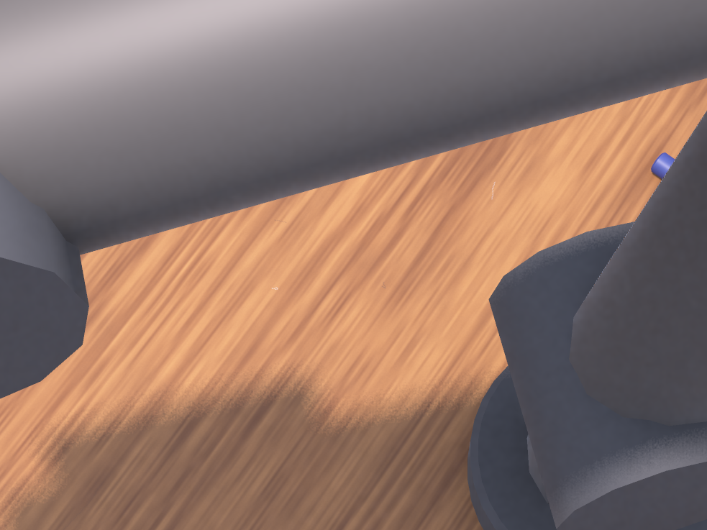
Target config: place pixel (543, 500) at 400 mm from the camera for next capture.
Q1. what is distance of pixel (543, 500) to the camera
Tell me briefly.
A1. 843 mm from the camera.

